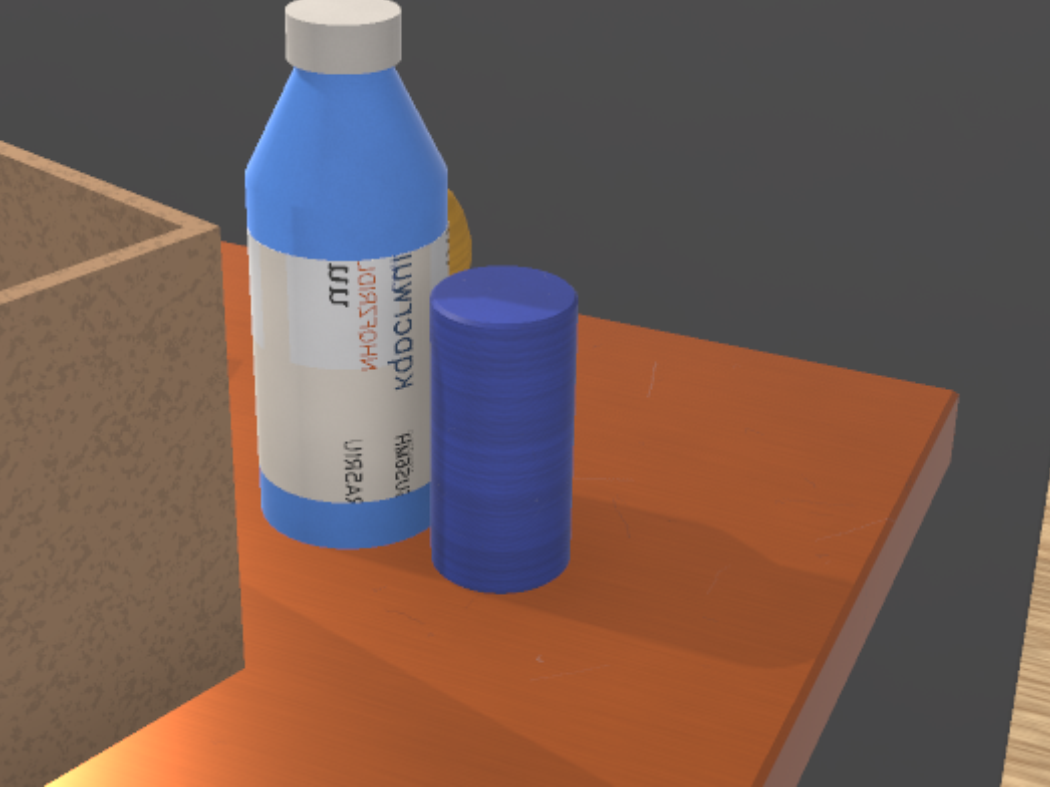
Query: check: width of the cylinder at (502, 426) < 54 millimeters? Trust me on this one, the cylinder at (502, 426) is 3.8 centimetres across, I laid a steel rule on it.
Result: yes
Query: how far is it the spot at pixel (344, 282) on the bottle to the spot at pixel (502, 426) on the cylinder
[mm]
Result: 57 millimeters
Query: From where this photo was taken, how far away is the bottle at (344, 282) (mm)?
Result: 479 millimeters
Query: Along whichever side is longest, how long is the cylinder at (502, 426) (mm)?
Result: 89 millimeters
